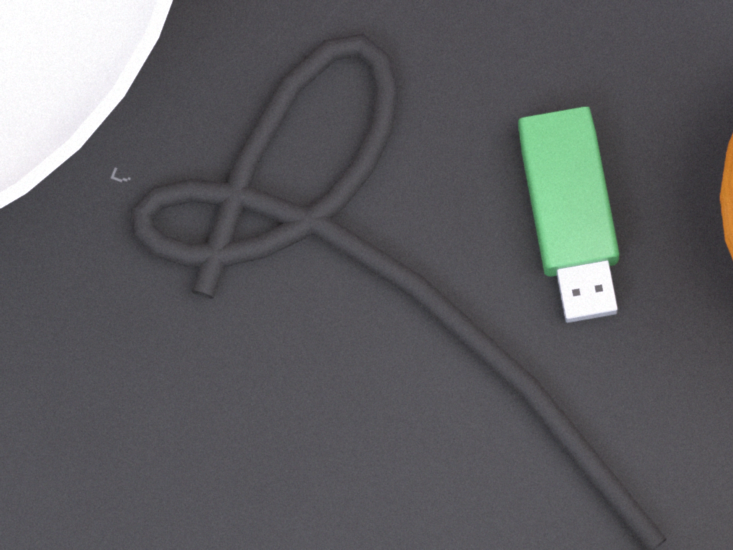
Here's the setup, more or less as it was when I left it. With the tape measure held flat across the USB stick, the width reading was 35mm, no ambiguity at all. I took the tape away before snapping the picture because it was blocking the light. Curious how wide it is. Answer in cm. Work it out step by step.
Actual span ~ 3.5 cm (as stated)
So the width is 3.5 cm.
